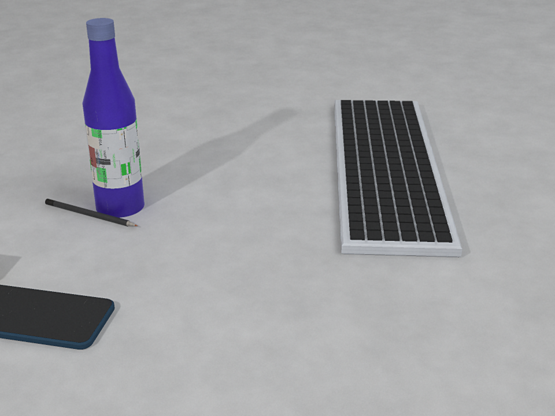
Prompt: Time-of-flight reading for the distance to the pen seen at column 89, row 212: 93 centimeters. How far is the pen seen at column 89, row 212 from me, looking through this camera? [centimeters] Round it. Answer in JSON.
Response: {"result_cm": 93}

